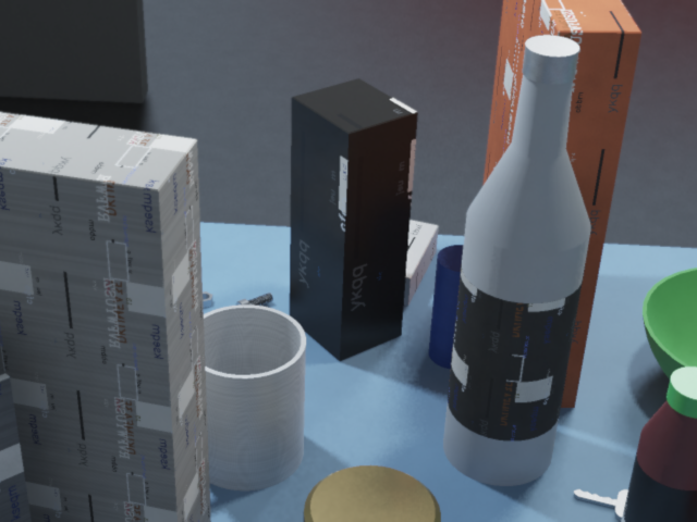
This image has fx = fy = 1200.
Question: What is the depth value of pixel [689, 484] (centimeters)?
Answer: 68.7 centimeters.

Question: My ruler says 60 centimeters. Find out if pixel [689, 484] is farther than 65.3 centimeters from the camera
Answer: No.

